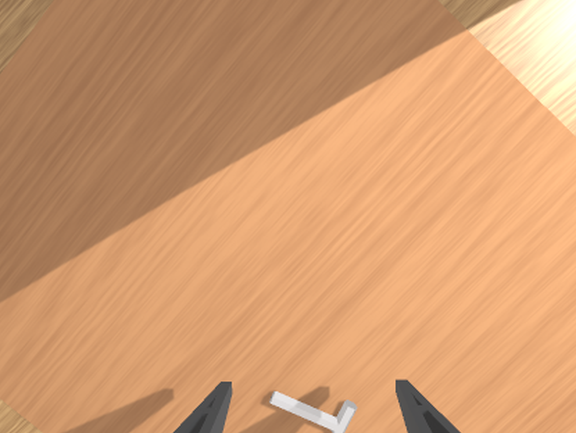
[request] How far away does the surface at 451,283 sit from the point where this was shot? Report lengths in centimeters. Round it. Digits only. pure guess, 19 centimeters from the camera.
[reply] 20
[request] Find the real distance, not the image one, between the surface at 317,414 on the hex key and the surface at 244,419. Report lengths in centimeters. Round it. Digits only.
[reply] 4
